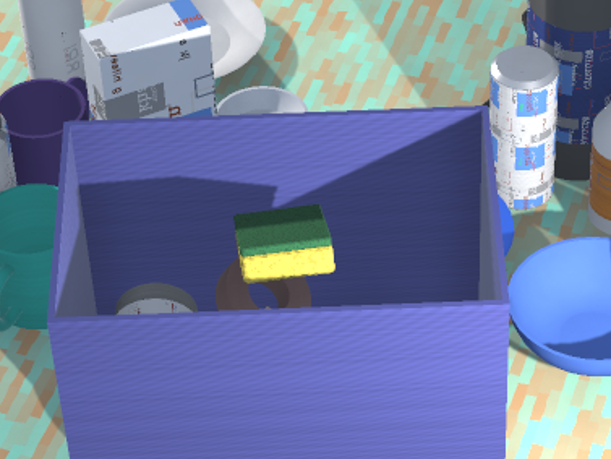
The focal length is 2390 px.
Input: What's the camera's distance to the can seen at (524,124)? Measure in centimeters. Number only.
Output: 187
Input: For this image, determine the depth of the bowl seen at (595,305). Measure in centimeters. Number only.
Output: 185
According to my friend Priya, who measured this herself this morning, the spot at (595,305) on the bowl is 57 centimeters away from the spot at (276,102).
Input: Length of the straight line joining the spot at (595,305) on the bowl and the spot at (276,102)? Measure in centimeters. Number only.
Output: 57
